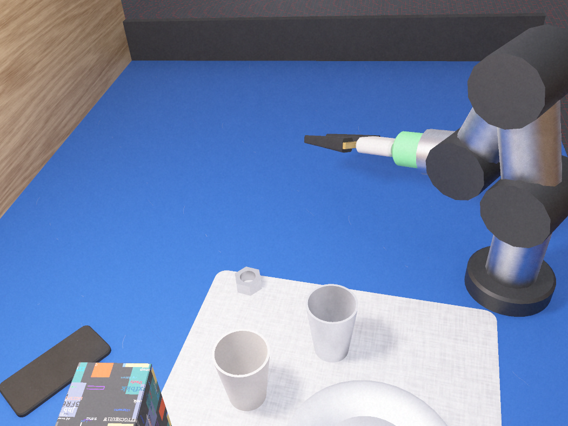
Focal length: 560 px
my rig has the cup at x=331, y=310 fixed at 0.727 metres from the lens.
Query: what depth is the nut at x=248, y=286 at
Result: 0.803 metres
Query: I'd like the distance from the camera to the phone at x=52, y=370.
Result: 0.718 metres
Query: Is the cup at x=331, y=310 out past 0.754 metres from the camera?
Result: Nope
